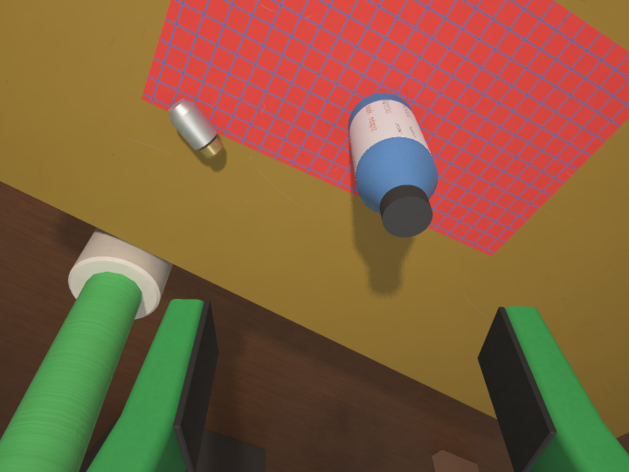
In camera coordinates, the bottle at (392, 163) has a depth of 11.2 in.
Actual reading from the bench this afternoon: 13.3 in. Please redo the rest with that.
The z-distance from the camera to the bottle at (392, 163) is 13.3 in.
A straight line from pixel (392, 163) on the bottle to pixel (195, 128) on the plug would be 7.5 in long.
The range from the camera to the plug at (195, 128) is 16.5 in.
